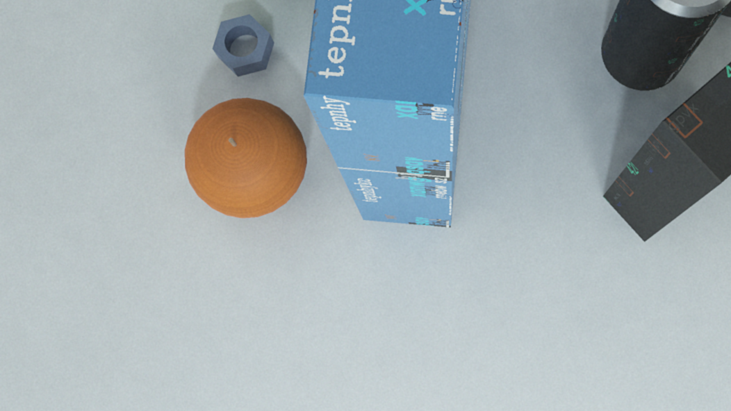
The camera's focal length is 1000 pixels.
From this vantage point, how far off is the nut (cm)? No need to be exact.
63 cm.
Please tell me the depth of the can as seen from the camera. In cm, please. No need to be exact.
50 cm.
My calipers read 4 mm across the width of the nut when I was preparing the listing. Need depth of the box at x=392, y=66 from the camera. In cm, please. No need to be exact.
36 cm.
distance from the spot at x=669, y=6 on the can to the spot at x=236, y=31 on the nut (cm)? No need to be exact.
28 cm.
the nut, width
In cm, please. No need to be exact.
4 mm can't be right. It looks like about 4 cm.
